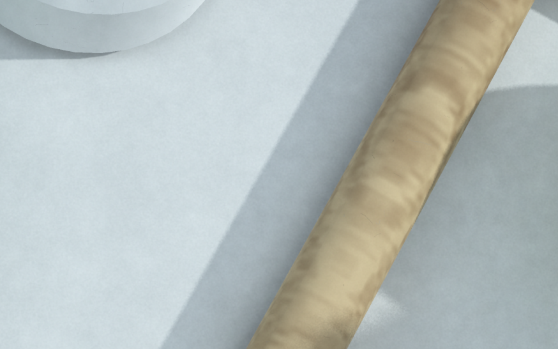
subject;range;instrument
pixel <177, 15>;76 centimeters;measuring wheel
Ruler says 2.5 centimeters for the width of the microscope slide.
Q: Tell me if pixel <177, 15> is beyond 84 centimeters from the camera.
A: Nope.
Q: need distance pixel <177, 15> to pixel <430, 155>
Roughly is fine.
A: It comes to 7 centimeters.
